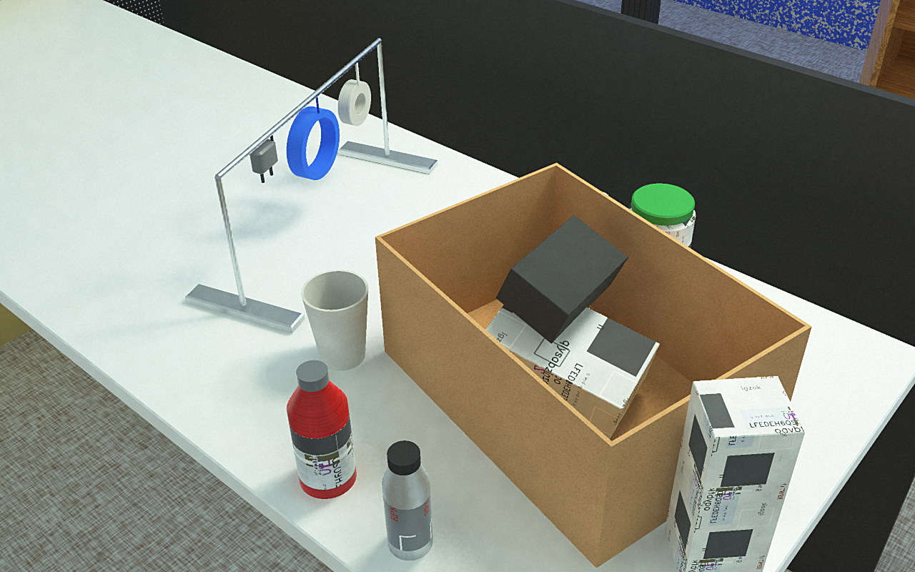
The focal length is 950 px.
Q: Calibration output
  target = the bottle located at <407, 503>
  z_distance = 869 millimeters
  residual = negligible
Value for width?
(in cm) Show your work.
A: Depth = 86.9 cm (your figure)
Opposite edges: (384, 502), (430, 498)
Size in the image = sqrt((430 - 384)^2 + (502 - 498)^2) = 46 px
Actual size = depth * size in the image / focal length = 86.9 * 46 / 950 = 4.2 cm
